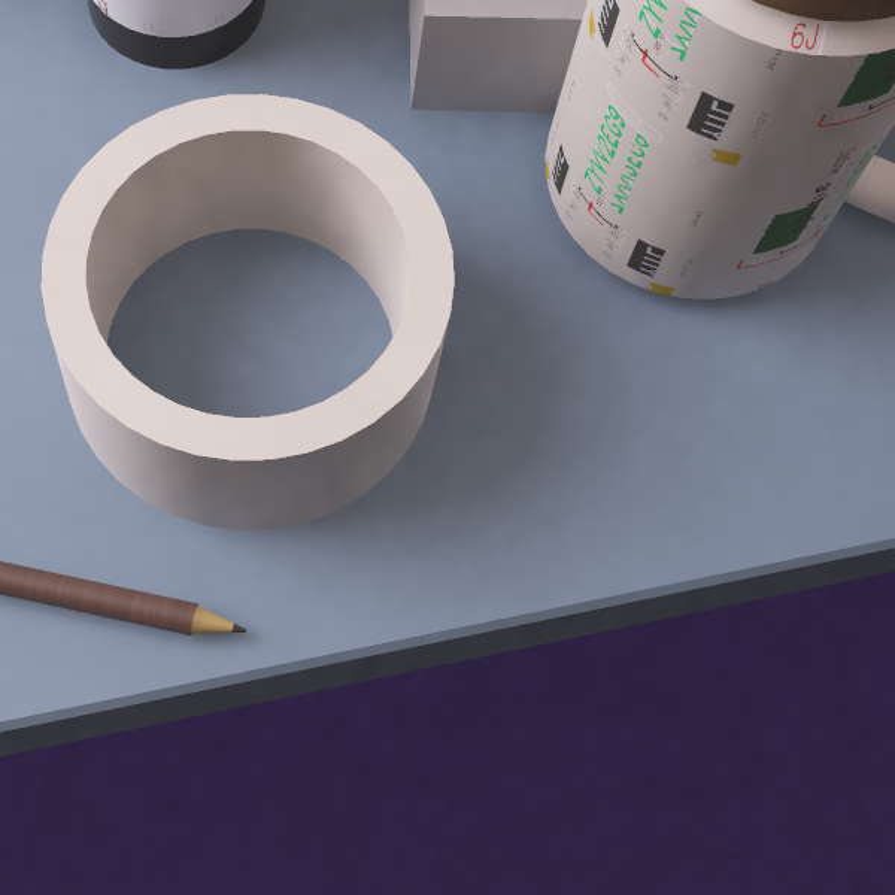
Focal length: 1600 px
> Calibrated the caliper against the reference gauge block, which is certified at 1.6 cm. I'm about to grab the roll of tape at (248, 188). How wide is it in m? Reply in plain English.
0.095 m or so.
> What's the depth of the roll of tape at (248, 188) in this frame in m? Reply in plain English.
I'd estimate 0.414 m.
